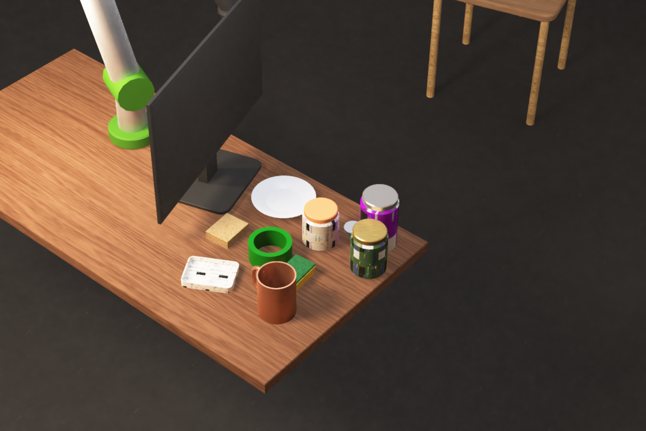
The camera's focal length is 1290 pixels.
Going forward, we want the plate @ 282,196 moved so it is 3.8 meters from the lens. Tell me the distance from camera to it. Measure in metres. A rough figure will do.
3.1 meters
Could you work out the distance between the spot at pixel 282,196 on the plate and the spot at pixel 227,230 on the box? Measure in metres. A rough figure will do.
0.2 meters
